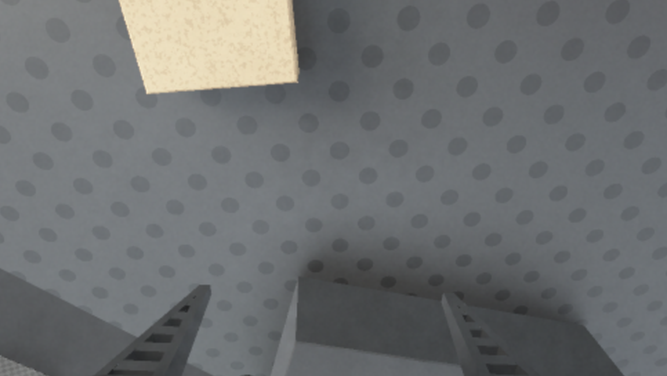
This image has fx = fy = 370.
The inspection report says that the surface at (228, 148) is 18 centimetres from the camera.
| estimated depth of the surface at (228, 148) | 18 centimetres |
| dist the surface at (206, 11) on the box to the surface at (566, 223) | 21.2 centimetres |
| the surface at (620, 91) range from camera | 17.7 centimetres |
